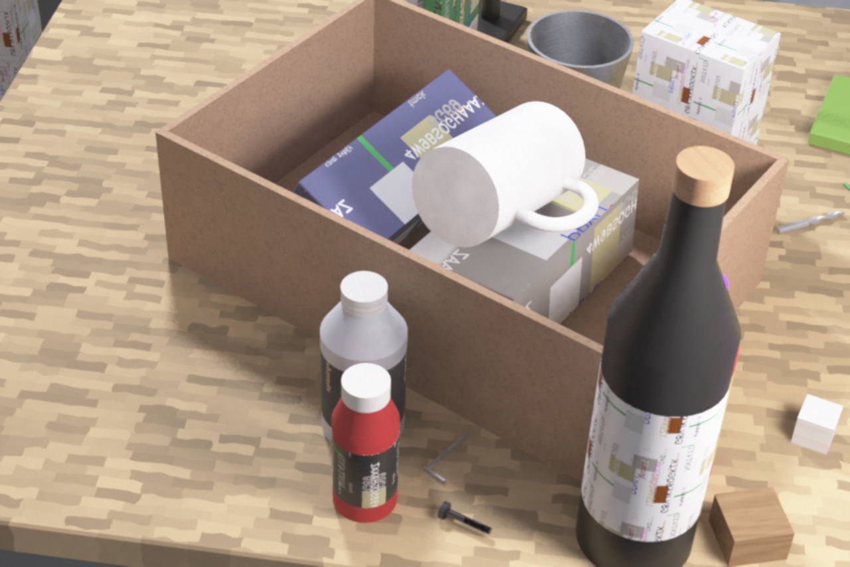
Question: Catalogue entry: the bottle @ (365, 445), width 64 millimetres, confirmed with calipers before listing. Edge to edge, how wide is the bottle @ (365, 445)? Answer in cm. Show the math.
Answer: Actual size = 6.4 cm (given)
Answer: 6.4 cm
